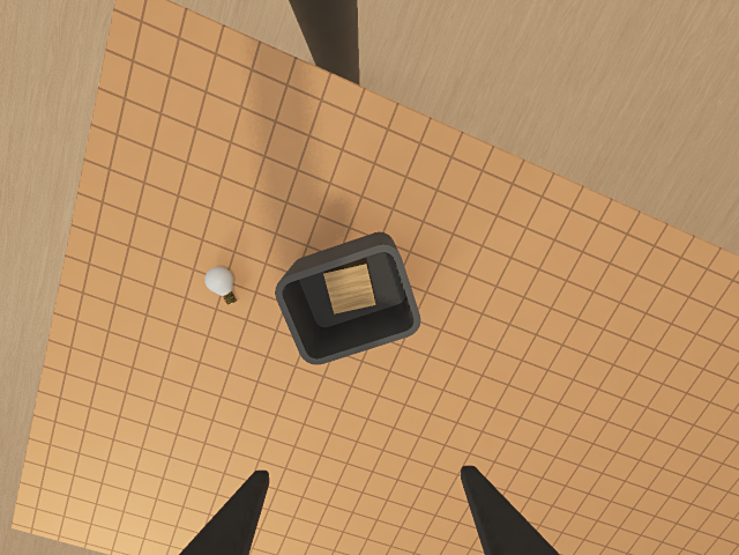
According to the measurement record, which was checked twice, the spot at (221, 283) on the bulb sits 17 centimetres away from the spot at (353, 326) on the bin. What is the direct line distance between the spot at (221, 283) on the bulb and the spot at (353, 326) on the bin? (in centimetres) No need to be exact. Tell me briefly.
You said it's 17 centimetres.
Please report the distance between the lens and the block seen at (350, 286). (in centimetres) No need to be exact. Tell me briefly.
43 centimetres.
